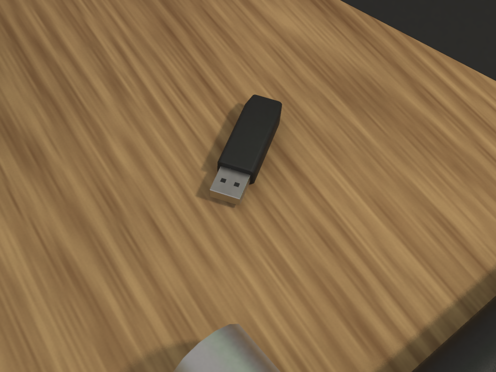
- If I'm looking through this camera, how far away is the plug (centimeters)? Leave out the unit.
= 25.8
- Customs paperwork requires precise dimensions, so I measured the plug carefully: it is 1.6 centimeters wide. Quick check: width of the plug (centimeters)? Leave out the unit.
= 1.6
